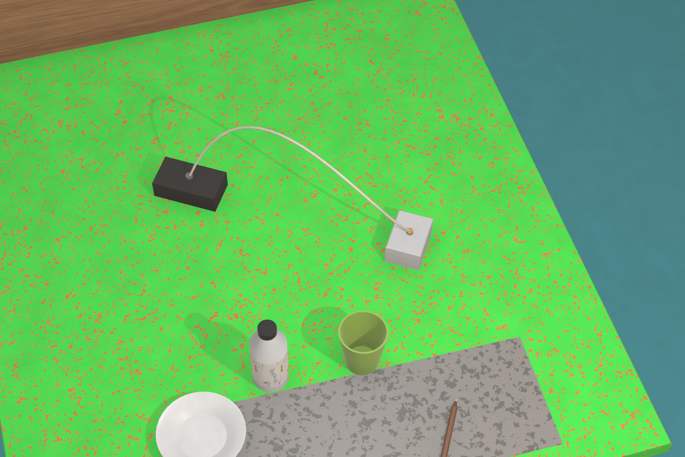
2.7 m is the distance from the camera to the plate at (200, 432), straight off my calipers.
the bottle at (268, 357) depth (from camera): 2.6 m
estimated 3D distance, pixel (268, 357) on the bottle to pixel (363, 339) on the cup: 0.3 m
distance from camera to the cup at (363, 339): 2.8 m
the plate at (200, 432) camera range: 2.7 m
